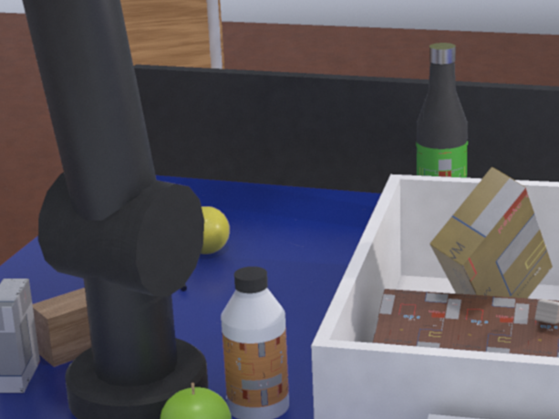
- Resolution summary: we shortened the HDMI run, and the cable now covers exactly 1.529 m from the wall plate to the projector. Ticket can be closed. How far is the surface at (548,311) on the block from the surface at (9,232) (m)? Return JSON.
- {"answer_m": 2.866}
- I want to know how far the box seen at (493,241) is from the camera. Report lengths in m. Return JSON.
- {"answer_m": 1.157}
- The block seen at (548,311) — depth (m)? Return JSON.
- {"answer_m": 1.123}
